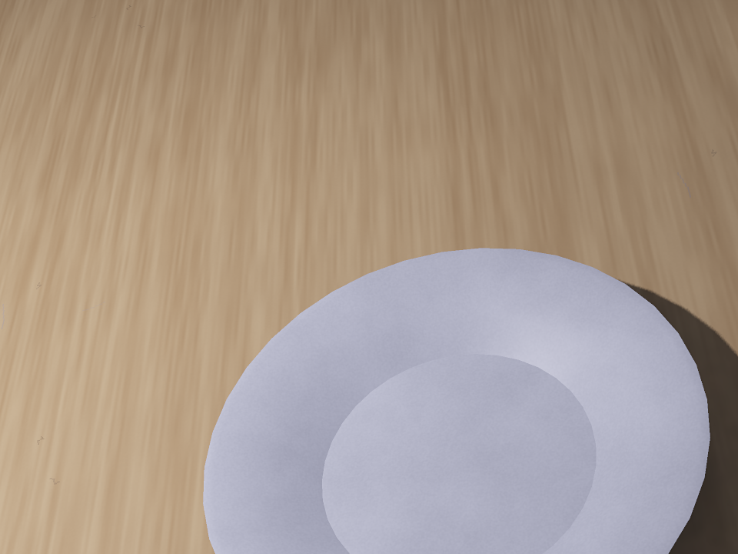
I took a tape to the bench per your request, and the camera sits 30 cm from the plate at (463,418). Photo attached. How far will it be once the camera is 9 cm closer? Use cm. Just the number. 21
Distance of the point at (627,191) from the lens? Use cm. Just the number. 34
